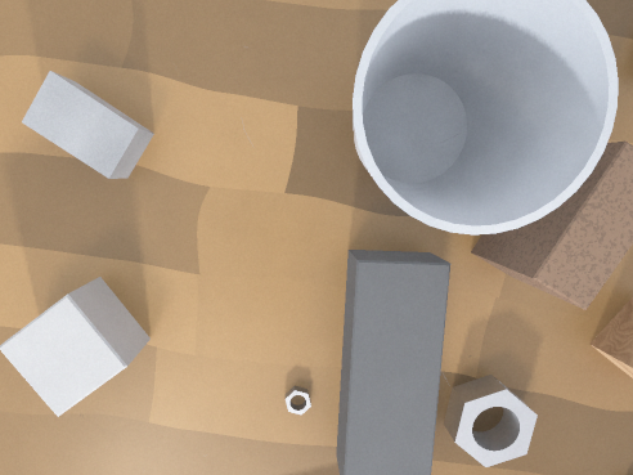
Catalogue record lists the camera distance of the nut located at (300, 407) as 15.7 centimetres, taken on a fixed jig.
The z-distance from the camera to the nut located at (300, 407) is 15.7 centimetres.
